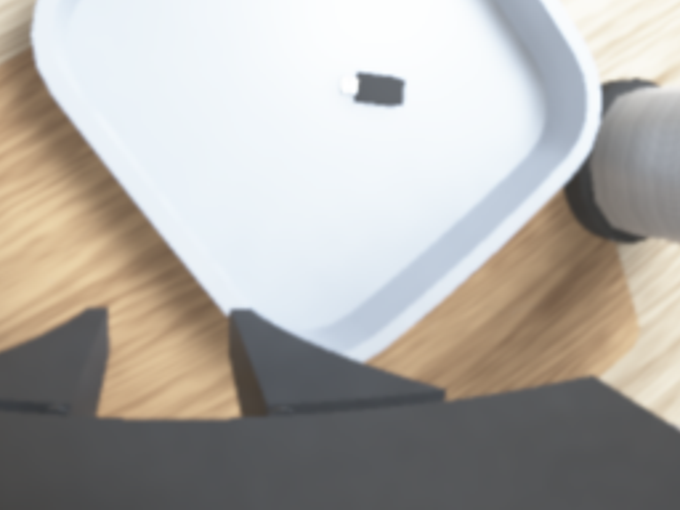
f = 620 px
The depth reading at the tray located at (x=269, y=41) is 263 millimetres.
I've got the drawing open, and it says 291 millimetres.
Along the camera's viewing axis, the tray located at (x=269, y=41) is 291 millimetres out.
